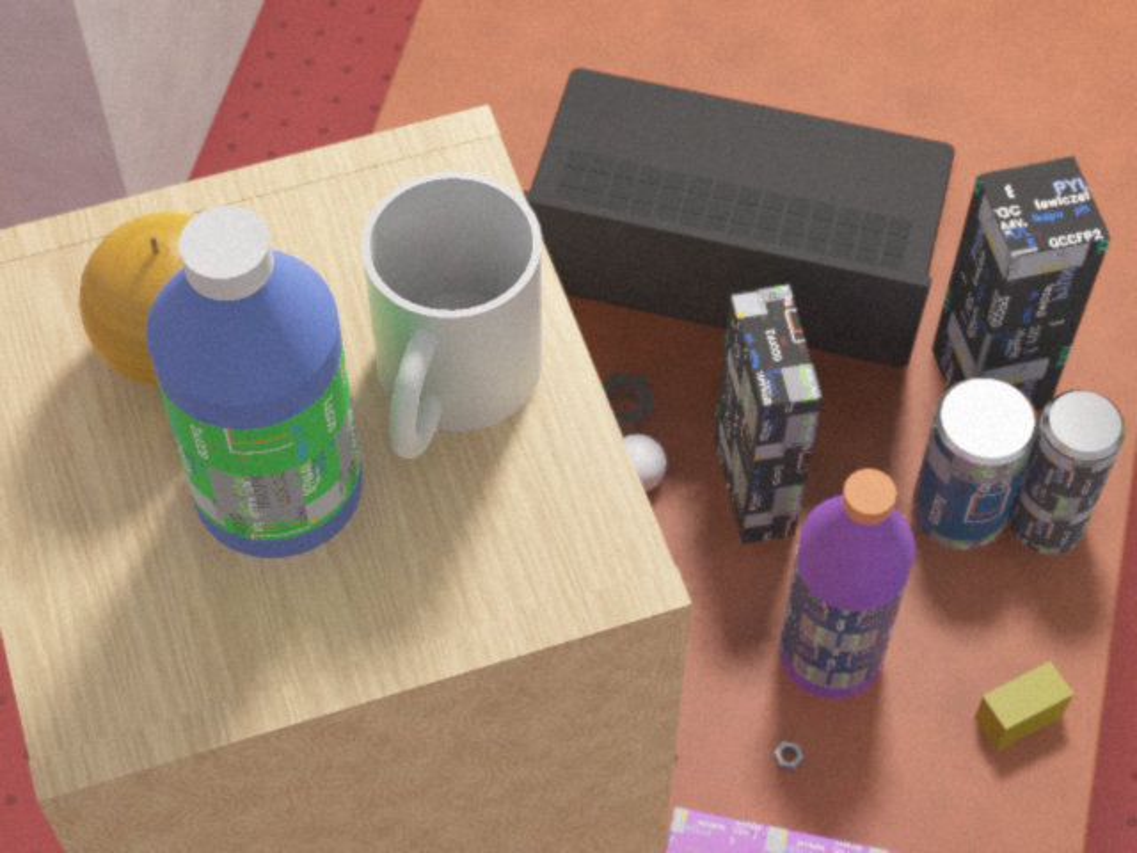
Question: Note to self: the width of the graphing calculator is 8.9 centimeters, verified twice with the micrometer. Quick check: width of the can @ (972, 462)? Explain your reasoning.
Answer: Depth ≈ 141.9 cm
Opposite edges: (924, 450), (1020, 477)
Size in the image = √((1020 − 924)² + (477 − 450)²) = 100 px
Focal length ≈ 2180 px
Physical size = depth × size in the image / focal length = 141.9 × 100 / 2180 = 6.5 cm
